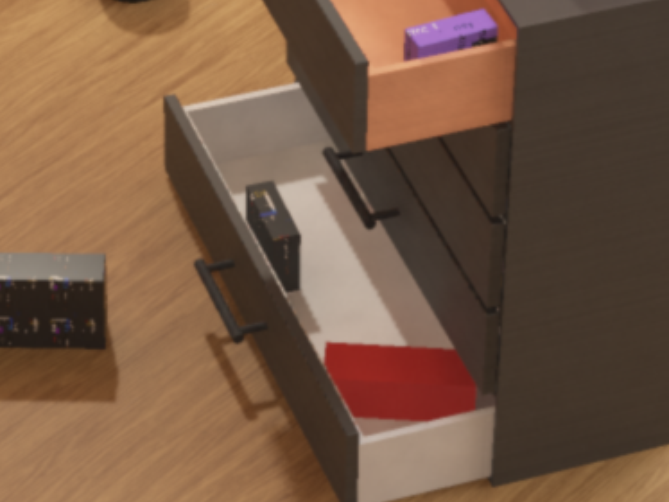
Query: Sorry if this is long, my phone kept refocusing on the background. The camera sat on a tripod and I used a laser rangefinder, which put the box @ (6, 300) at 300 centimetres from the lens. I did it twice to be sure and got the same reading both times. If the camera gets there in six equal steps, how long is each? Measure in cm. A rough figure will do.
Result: 50 centimetres.
